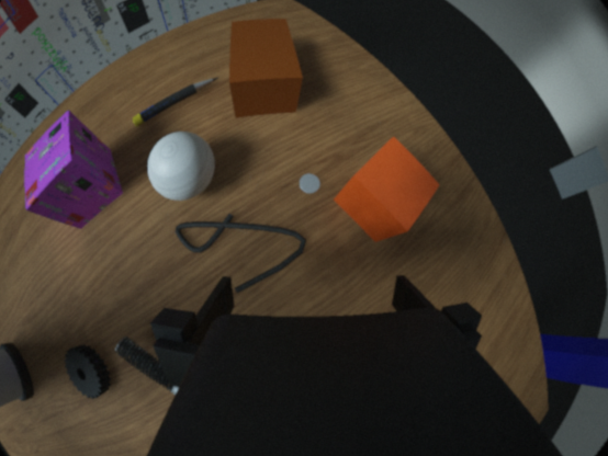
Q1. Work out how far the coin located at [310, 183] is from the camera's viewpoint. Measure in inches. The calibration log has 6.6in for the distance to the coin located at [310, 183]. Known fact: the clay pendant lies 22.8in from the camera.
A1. 6.6

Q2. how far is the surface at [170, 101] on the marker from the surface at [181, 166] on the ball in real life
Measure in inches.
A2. 3.9

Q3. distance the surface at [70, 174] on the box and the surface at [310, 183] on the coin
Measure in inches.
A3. 6.6

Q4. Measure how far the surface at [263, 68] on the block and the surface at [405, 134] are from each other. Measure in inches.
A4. 5.5

